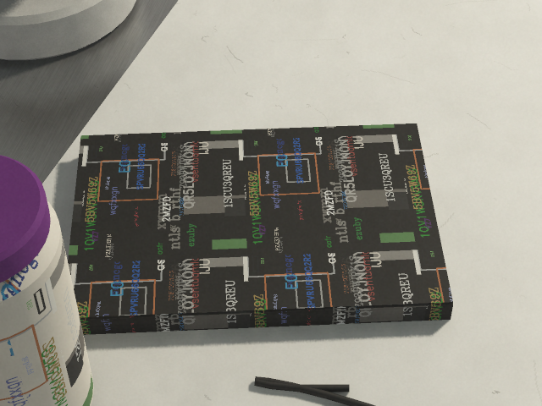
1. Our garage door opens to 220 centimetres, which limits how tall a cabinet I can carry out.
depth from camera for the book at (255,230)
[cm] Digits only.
59
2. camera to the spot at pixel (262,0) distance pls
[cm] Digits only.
75.2
